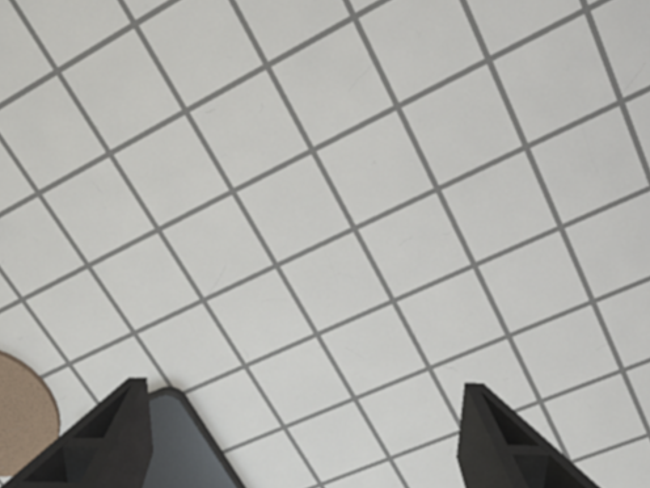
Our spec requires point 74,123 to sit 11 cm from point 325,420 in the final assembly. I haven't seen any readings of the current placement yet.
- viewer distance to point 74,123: 32 cm.
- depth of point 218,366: 37 cm.
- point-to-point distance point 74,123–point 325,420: 21 cm.
